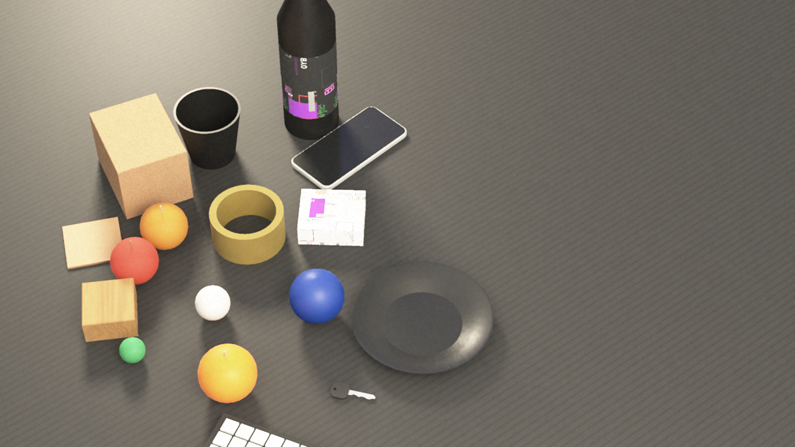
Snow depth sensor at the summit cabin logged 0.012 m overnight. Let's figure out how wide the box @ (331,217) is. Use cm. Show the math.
Distance ≈ 188.0 cm
Endpoints: (299, 216), (364, 218)
Size in the image = √((364 - 299)² + (218 - 216)²) = 65 px
Focal length ≈ 1470 px
True size = distance × size in the image / focal length = 188.0 × 65 / 1470 = 8.3 cm
